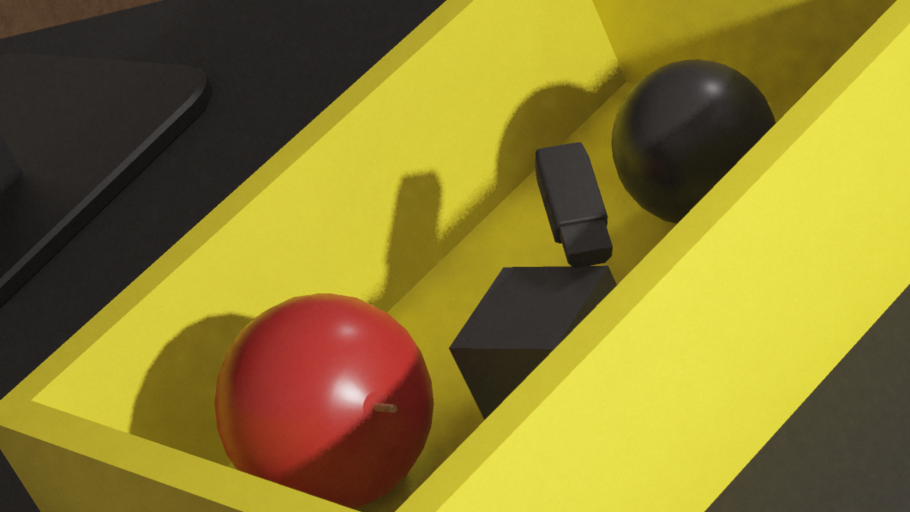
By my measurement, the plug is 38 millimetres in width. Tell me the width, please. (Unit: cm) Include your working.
Real size ≈ 3.8 cm (given)
There's nothing to calculate: the width is 3.8 cm.
